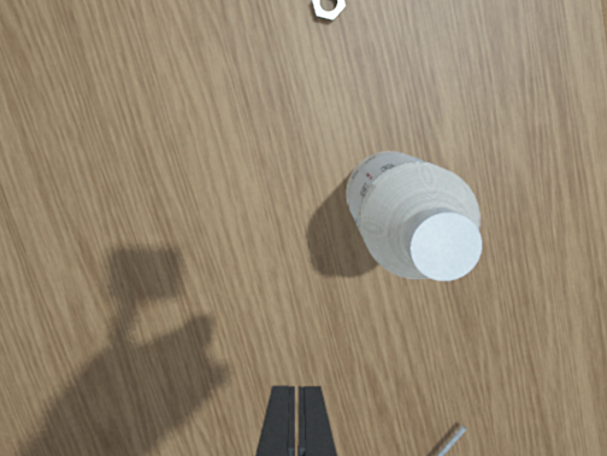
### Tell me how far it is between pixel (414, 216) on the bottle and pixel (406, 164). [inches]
about 1.9 in

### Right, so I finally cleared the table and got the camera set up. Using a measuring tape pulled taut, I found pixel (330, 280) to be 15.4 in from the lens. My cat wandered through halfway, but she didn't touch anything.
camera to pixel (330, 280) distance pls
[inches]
15.4 in

